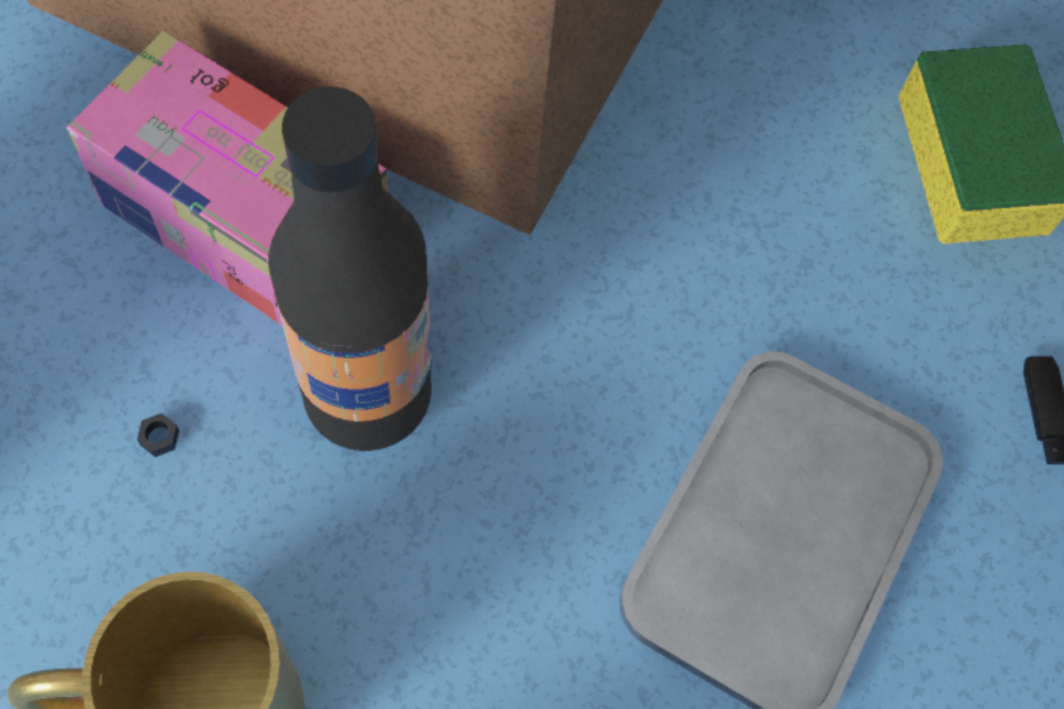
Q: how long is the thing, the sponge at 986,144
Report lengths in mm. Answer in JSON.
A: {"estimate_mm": 98}
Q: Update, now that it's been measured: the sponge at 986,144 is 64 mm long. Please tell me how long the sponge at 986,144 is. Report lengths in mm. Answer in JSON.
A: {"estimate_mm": 64}
